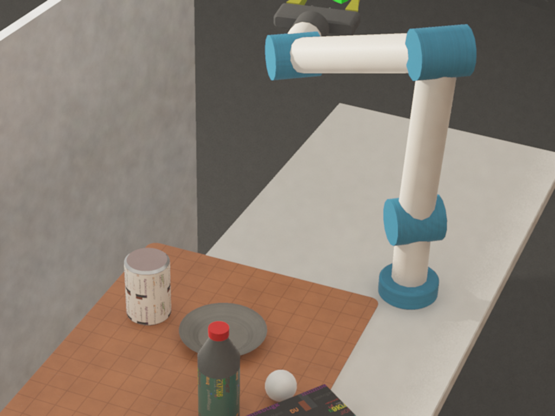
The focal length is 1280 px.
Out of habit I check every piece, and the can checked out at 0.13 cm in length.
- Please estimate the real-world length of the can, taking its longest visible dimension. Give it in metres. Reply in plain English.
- That 0.13 cm doesn't fit this picture. I'd estimate 0.13 m.
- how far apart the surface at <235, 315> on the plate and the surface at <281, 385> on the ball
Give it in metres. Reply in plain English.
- My estimate is 0.22 m.
